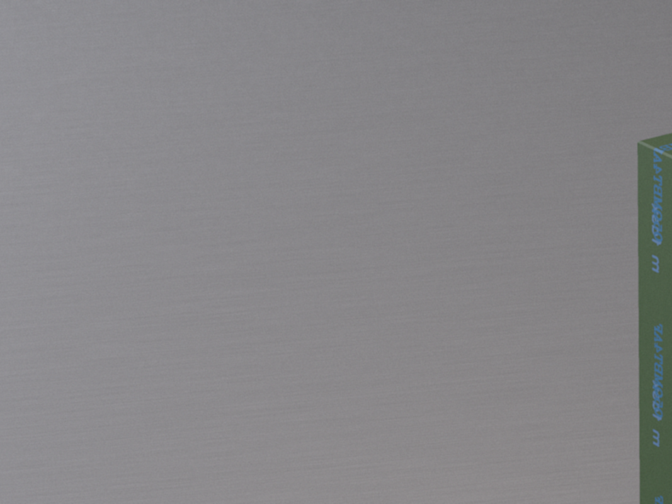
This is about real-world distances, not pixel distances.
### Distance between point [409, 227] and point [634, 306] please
0.17 metres

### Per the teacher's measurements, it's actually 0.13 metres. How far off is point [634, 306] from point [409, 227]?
0.13 metres

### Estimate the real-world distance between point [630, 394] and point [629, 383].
0.01 metres

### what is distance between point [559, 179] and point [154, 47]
0.29 metres

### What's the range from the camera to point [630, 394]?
1.07 metres

